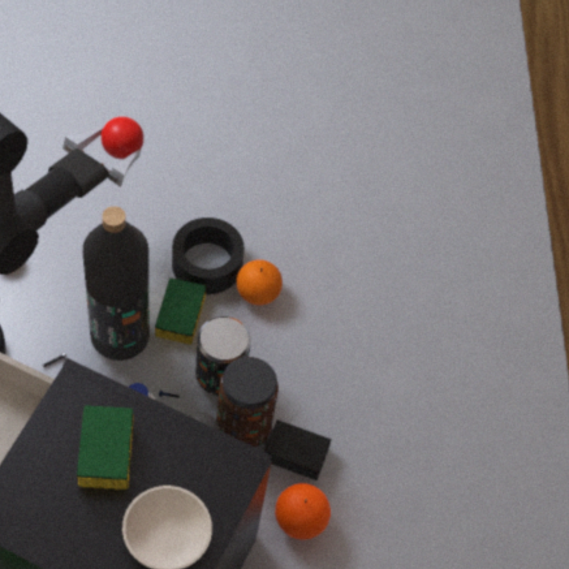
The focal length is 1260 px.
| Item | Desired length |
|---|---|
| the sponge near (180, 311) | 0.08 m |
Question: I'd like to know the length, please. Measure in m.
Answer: 0.09

